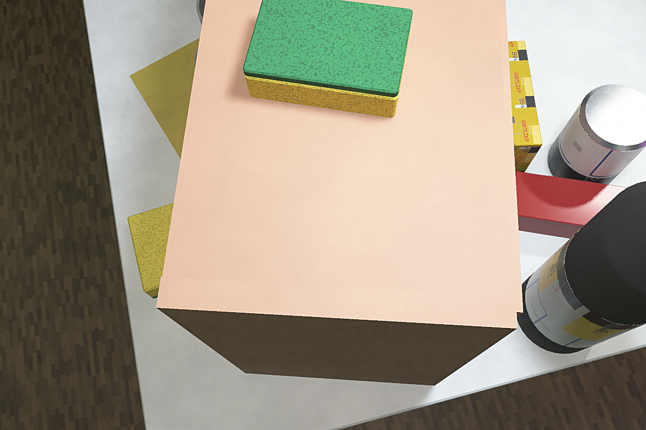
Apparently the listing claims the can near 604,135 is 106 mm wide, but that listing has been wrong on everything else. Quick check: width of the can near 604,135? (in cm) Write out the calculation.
Depth: about 59.4 cm
Edge pixels: (571, 116), (633, 159)
Size in pixels = sqrt((633 - 571)^2 + (159 - 116)^2) = 75 px
Focal length: about 610 px
Actual size = depth * size in pixels / focal length = 59.4 * 75 / 610 = 7.3 cm
